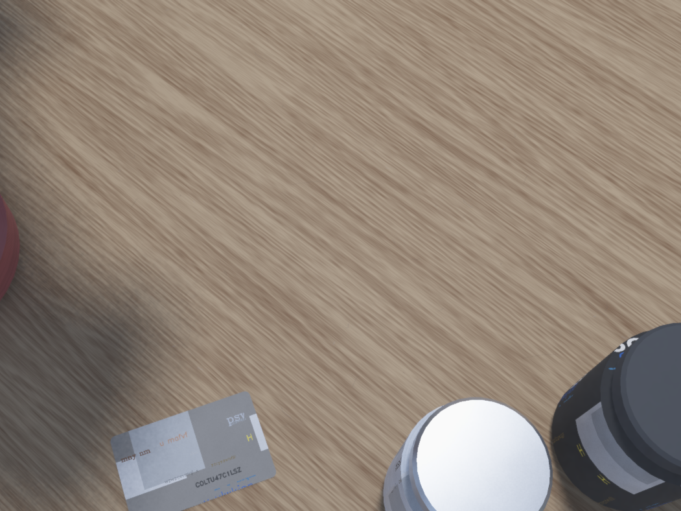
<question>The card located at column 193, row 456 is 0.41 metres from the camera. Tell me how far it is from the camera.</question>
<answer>Measured from the camera, the card located at column 193, row 456 is 0.41 metres away.</answer>
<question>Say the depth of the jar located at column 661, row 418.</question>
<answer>The distance from the camera to the jar located at column 661, row 418 is 0.34 metres.</answer>
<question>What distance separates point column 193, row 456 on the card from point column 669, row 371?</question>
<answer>The direct distance between point column 193, row 456 on the card and point column 669, row 371 works out to 0.23 metres.</answer>
